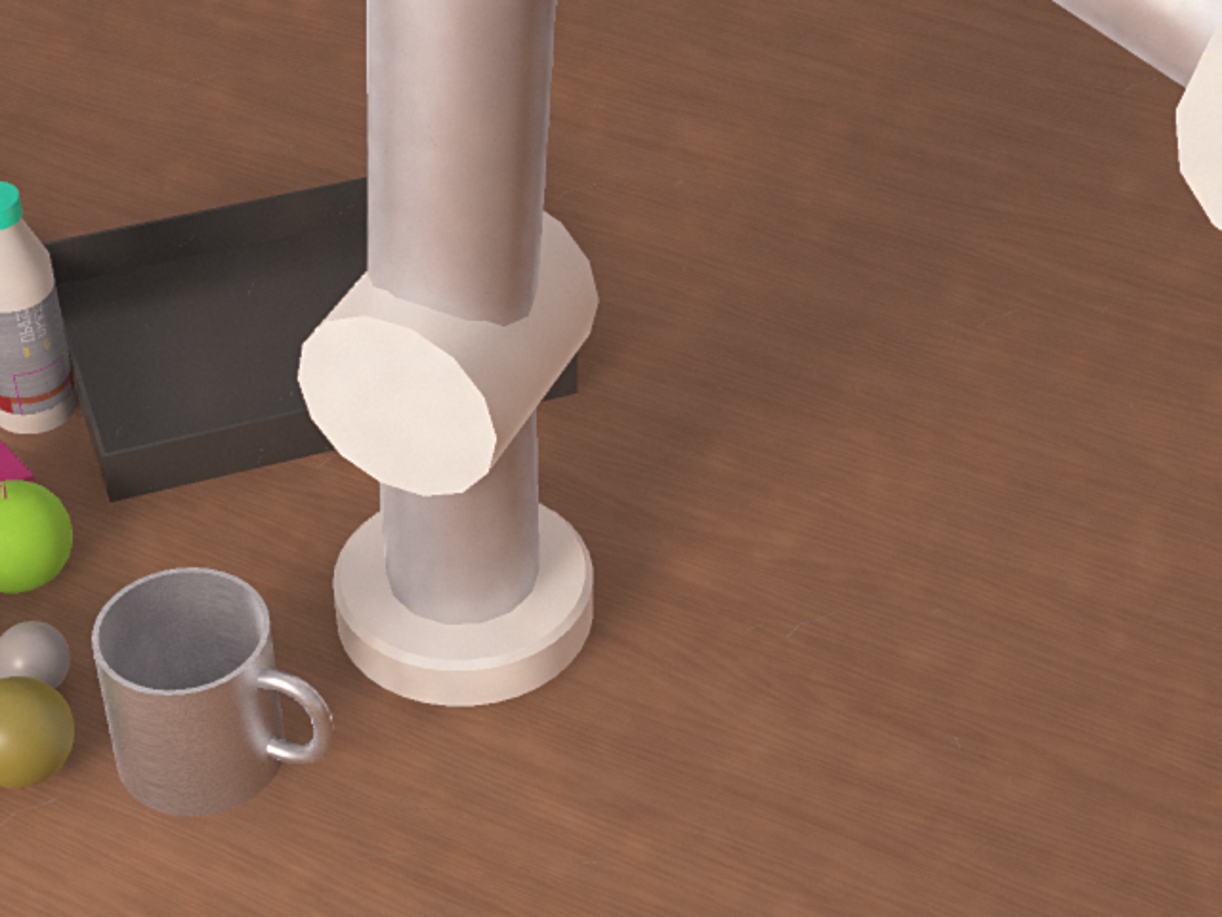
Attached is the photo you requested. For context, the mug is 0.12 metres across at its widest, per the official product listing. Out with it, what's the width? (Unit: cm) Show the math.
Real size ≈ 12.0 cm (given)
There's nothing to calculate: the width is 12.0 cm.
